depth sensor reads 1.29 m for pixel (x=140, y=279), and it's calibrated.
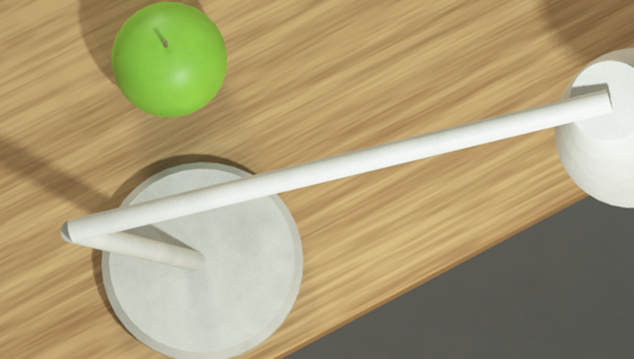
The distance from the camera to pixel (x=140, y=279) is 1.29 m.
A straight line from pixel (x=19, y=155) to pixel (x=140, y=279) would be 0.12 m long.
